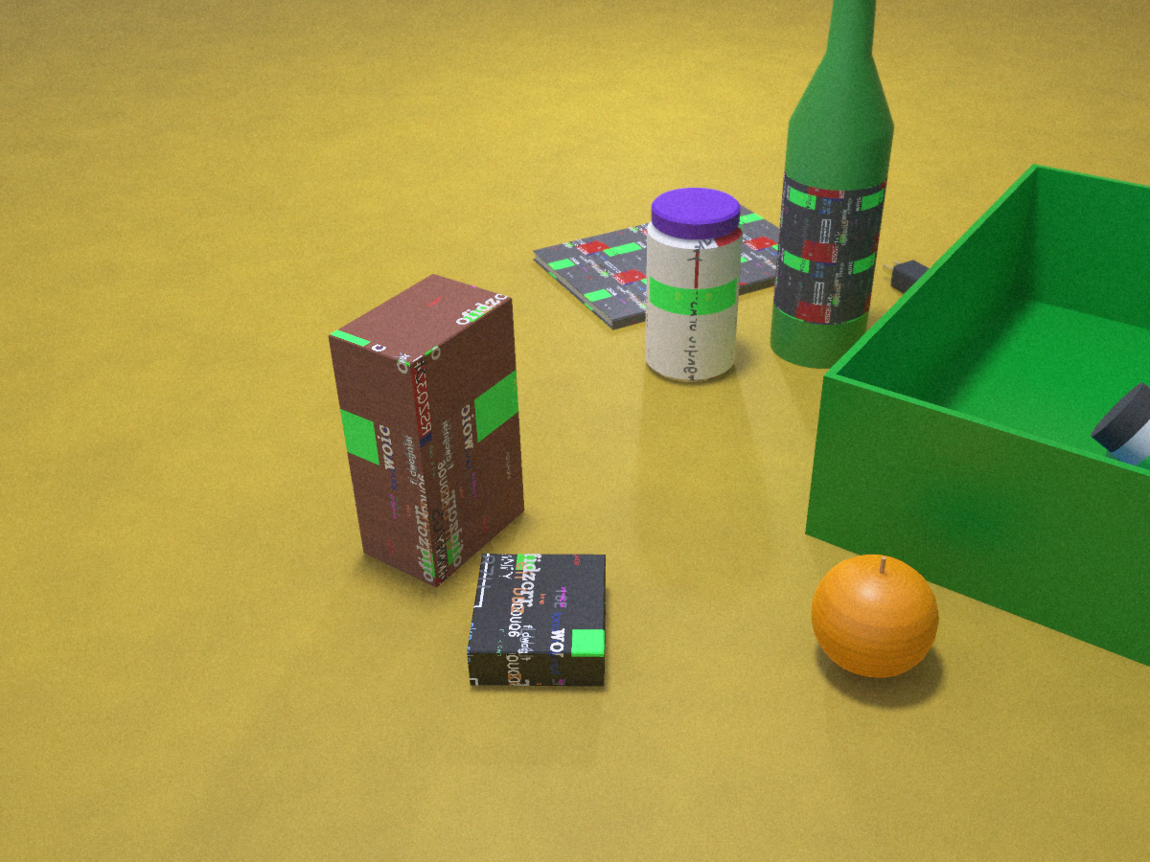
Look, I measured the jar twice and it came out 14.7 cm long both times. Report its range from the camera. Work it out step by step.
Actual span = 14.7 cm (given)
Opposite edges: (692, 381), (695, 188)
Span in pixels = √((695 − 692)² + (381 − 188)²) = 193 px
Focal length ≈ 1140 px
Depth = focal length × actual span ÷ span in pixels = 1140 × 14.7 ÷ 193 = 86.8 cm
